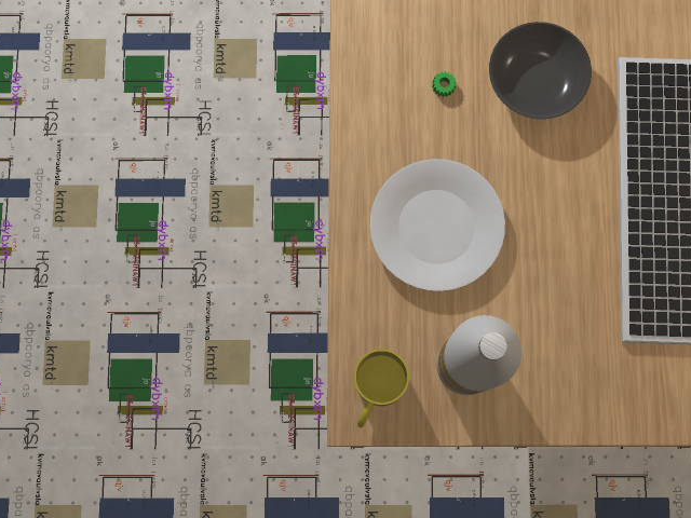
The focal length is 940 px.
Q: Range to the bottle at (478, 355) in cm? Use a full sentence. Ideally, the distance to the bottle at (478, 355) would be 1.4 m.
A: The camera is separated from the bottle at (478, 355) by 107.1cm.
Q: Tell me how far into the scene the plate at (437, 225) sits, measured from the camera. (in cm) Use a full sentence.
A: The camera sees the plate at (437, 225) at a depth of 138.6cm.
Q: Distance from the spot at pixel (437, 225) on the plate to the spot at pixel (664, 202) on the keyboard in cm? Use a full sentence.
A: A straight line from the spot at pixel (664, 202) on the keyboard to the spot at pixel (437, 225) on the plate would be 33.6cm long.
